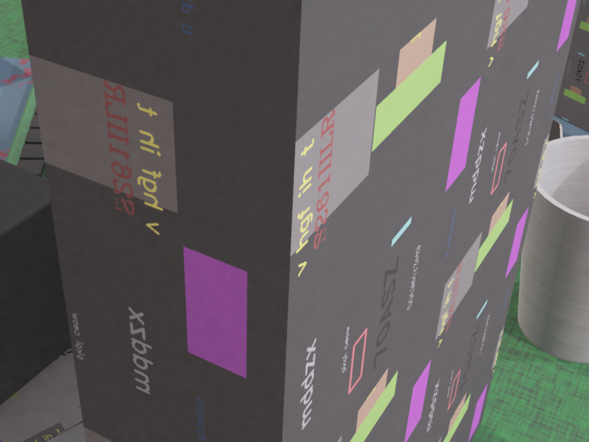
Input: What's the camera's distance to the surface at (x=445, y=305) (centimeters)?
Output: 27.3 centimeters, roughly.
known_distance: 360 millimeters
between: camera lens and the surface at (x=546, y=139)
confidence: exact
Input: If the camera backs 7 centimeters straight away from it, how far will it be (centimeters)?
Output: That comes to 43 centimeters.
